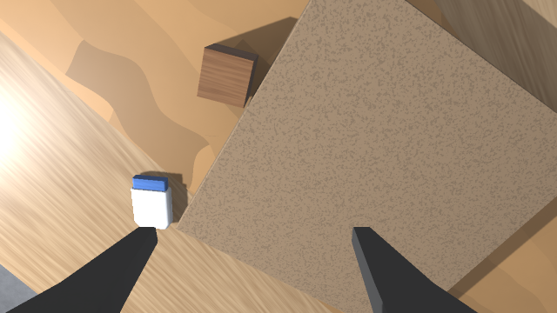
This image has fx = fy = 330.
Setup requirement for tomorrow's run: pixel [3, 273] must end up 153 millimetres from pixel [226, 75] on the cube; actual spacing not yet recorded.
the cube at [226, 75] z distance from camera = 214 millimetres
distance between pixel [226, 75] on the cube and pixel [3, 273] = 1748 millimetres
